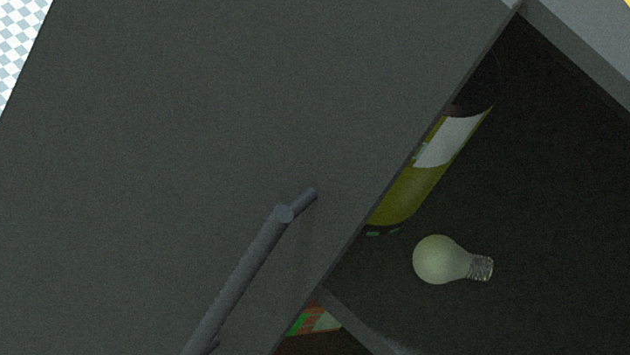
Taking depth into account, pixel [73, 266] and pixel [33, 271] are 3.8cm apart.
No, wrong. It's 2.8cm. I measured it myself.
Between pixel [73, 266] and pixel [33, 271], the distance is 2.8cm.
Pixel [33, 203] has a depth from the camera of 94.7cm.
